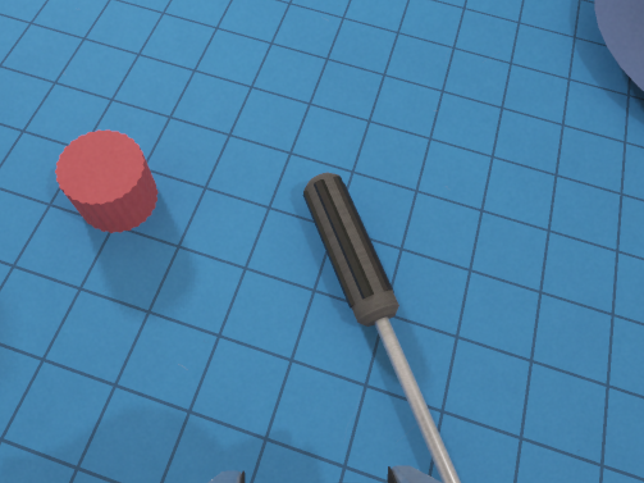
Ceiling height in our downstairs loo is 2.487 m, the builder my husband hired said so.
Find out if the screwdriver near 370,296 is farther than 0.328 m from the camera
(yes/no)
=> no
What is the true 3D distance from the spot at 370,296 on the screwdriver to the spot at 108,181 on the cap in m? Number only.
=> 0.13
